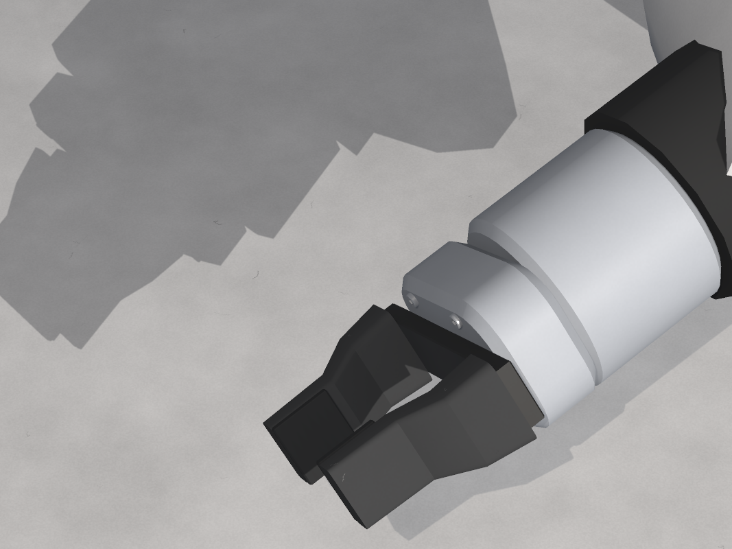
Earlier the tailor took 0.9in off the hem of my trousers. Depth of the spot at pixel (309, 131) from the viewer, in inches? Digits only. 36.2
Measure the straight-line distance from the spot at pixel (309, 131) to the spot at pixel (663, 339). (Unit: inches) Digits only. 7.5
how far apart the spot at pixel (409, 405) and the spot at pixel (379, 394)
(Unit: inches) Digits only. 2.4
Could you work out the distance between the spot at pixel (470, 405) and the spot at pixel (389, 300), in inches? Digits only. 9.4
